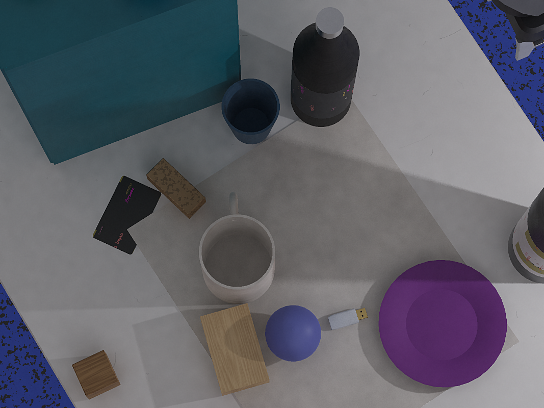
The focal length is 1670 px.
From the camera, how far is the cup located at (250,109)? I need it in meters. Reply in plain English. The distance from the camera to the cup located at (250,109) is 2.07 m.
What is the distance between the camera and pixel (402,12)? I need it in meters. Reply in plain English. Pixel (402,12) is at a depth of 2.1 m.
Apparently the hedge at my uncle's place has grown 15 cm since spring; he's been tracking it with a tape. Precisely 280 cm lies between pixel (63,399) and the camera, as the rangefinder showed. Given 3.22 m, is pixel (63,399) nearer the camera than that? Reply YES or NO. YES.
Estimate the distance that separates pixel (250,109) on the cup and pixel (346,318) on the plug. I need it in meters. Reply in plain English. The vector from pixel (250,109) on the cup to pixel (346,318) on the plug has a length of 0.29 m.
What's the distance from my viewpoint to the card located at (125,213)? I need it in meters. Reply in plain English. The card located at (125,213) has a depth from the camera of 2.08 m.
